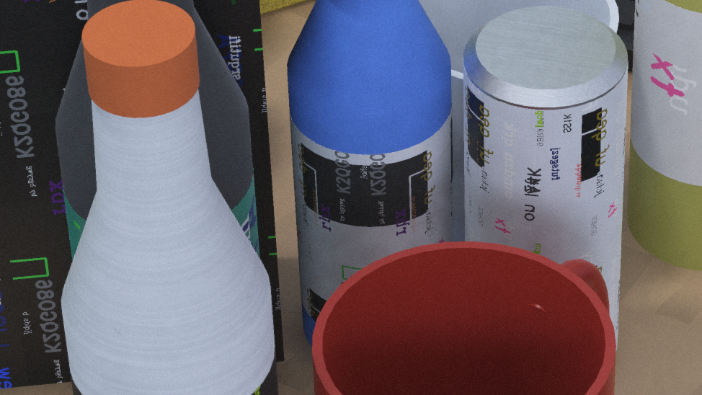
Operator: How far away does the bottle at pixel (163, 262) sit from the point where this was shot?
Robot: Measured from the camera, the bottle at pixel (163, 262) is 74.2 cm away.
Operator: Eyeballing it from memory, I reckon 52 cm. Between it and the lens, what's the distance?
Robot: Measured from the camera, the bottle at pixel (163, 262) is 74.2 cm away.
